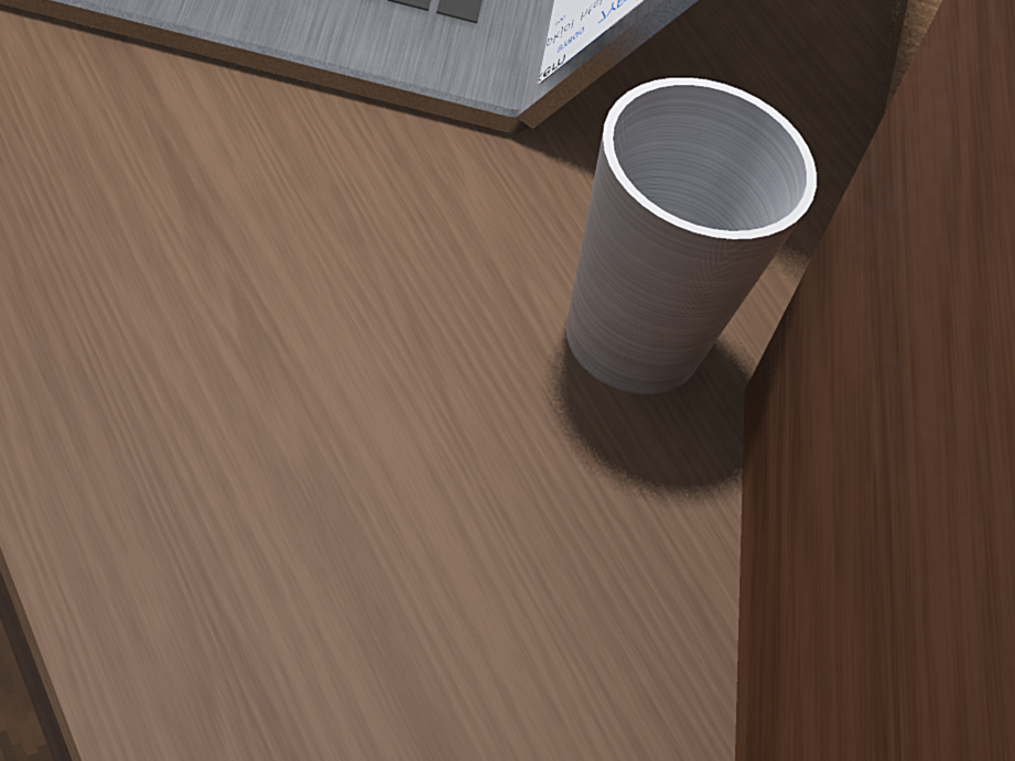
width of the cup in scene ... 60 mm.
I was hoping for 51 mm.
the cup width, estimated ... 60 mm.
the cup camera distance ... 591 mm.
